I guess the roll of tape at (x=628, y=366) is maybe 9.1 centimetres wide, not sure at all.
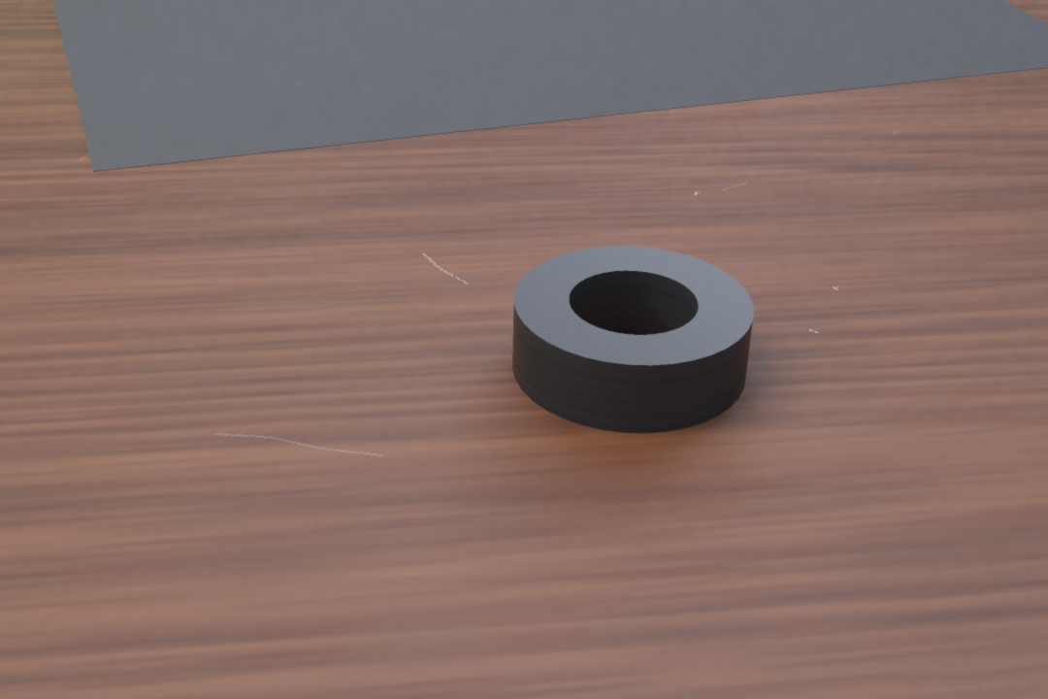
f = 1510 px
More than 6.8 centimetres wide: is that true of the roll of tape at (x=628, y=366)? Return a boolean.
False

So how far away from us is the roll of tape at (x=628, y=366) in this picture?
34.6 centimetres

